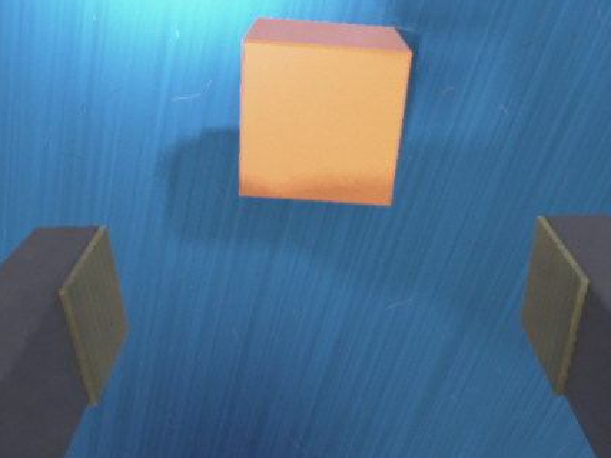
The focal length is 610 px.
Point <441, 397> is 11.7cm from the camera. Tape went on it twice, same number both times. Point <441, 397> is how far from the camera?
I'll go with the given 11.7cm.
